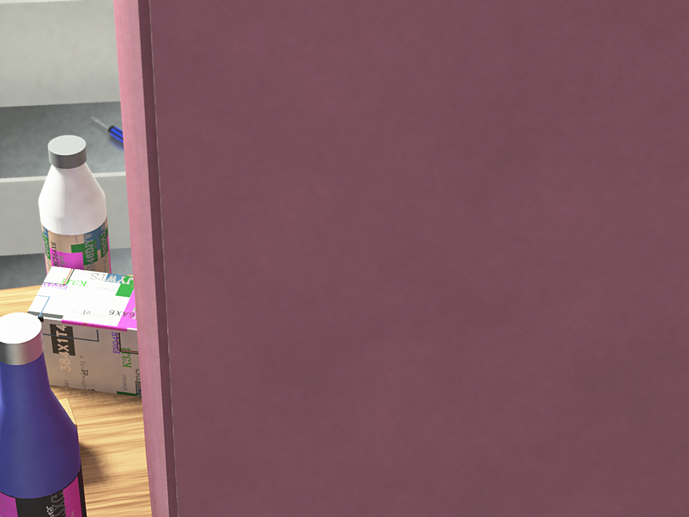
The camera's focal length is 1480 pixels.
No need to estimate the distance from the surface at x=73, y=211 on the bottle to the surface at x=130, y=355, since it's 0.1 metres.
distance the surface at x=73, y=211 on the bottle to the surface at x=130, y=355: 0.1 metres
